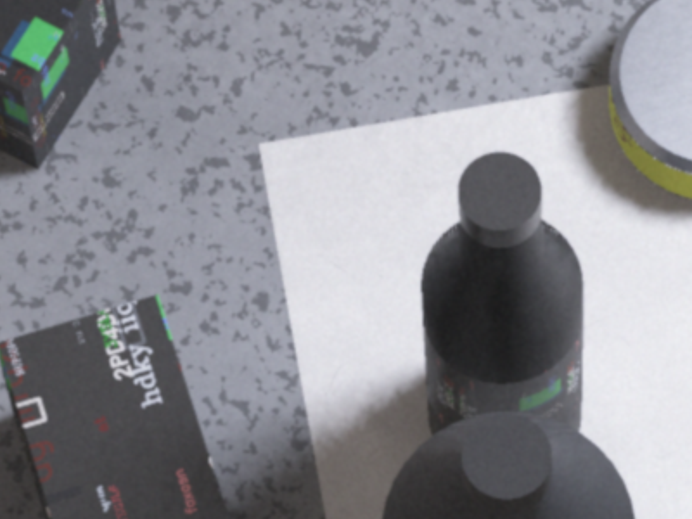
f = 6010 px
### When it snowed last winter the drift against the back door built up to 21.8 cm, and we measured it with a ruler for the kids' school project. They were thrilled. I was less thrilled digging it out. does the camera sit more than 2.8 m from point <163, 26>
No

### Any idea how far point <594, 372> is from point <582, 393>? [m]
0.04 m

